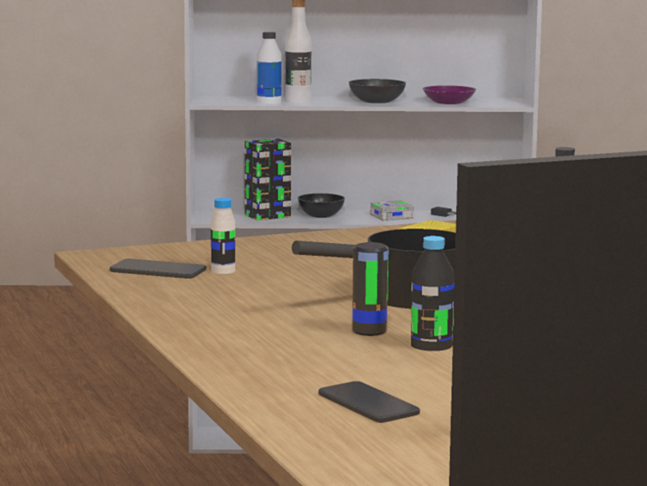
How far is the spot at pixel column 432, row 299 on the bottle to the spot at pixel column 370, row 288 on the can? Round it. About 0.1 m.
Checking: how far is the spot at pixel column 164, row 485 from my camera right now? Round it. About 3.6 m.
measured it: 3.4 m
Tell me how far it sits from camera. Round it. 3.4 m.
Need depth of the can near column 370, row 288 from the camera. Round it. About 2.3 m.
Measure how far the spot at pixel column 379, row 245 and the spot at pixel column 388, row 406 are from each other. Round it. About 0.4 m.
